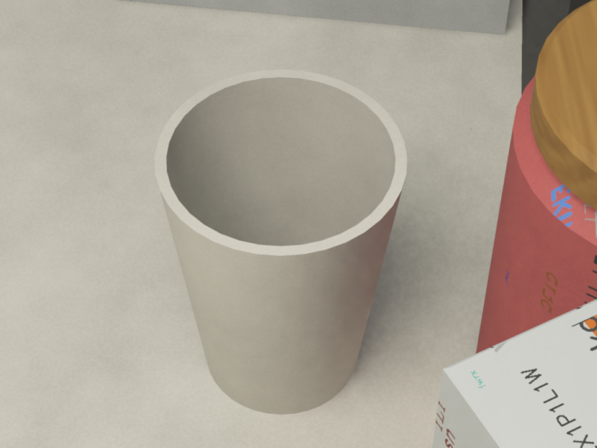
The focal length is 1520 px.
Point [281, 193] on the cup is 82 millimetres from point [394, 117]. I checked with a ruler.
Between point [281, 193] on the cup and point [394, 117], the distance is 82 millimetres.
